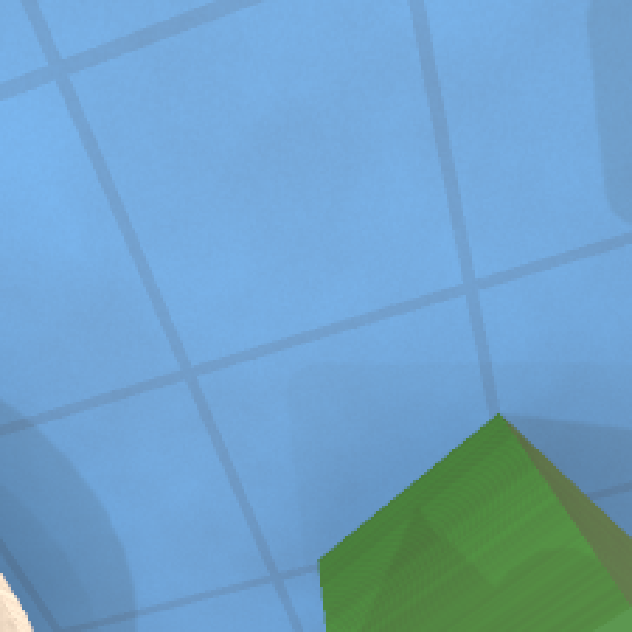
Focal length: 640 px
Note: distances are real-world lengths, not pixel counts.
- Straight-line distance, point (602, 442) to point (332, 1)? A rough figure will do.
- About 11 cm apart.
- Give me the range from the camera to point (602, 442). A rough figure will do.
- Depth: 15 cm.
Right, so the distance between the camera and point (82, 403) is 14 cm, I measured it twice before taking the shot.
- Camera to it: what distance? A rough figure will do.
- That's 14 cm.
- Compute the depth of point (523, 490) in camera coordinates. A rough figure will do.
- It's 13 cm away.
